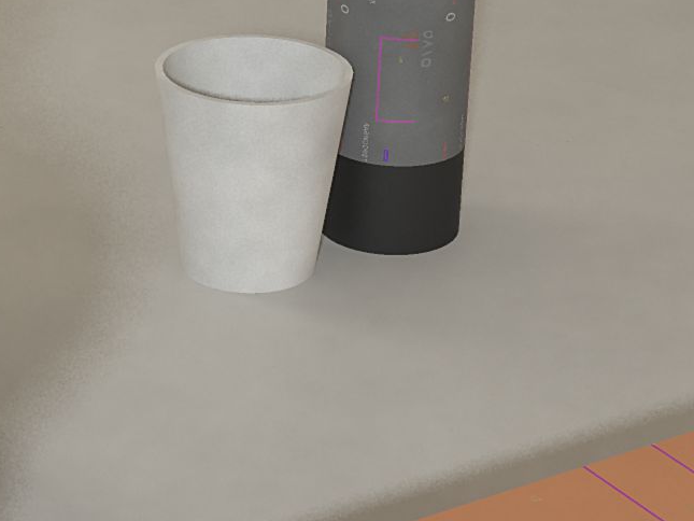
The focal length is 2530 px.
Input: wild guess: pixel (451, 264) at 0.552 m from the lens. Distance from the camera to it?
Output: Close to 1.038 m.
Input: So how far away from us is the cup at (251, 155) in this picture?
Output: Somewhere near 0.97 m.
